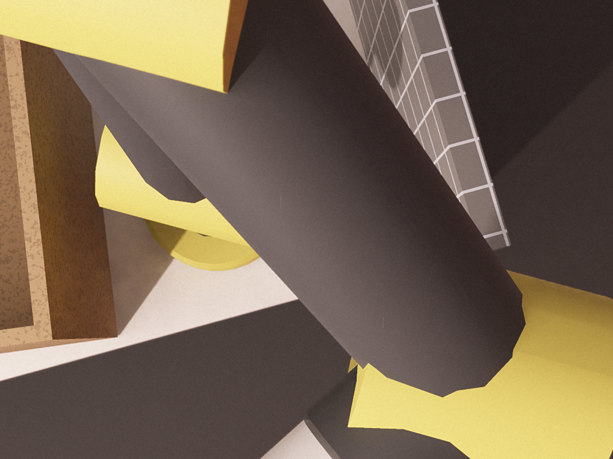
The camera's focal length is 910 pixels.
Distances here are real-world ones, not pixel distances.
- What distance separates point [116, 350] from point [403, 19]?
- 1117 mm
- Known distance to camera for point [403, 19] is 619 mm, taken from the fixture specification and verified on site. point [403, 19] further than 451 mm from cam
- Yep
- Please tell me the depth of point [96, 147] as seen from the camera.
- 795 mm
